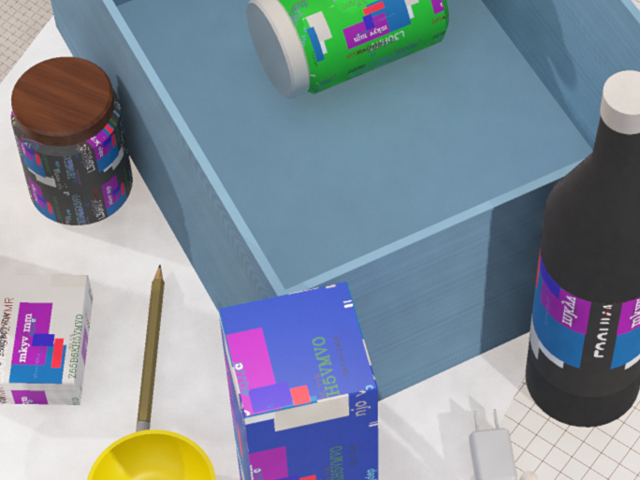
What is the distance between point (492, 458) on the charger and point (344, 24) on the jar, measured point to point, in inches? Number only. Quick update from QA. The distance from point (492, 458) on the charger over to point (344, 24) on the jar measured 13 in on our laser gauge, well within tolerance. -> 13
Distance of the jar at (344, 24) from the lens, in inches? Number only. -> 53.6
